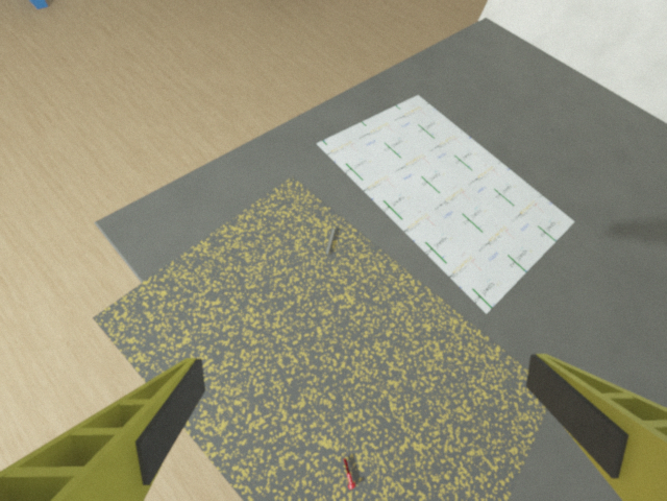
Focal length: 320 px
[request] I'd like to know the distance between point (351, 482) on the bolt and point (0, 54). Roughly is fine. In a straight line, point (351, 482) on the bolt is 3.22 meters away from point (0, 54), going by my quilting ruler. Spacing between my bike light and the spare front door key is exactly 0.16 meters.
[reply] 3.22 meters
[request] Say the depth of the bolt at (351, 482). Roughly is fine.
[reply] 0.33 meters
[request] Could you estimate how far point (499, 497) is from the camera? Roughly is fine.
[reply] 0.34 meters
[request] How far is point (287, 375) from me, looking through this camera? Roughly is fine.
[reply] 0.37 meters
